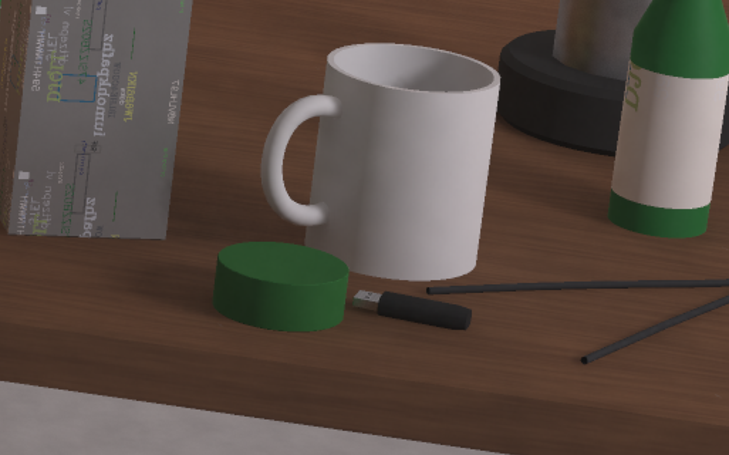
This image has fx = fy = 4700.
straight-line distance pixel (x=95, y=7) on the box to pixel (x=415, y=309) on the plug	0.2 m.
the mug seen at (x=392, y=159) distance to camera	2.17 m.
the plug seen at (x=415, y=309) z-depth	2.12 m.
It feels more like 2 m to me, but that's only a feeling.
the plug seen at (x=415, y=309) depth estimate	2.12 m.
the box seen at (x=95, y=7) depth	2.15 m.
